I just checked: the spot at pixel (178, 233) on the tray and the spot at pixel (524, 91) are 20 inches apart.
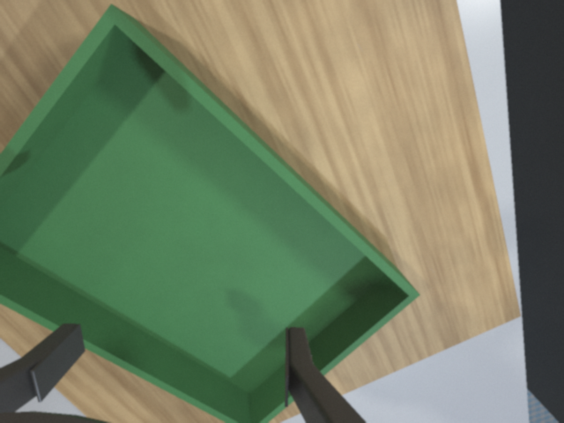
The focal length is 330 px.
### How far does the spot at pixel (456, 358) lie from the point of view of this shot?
9.4 inches

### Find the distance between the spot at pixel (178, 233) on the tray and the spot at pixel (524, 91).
20 inches

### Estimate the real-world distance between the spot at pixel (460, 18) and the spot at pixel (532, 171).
17.4 inches

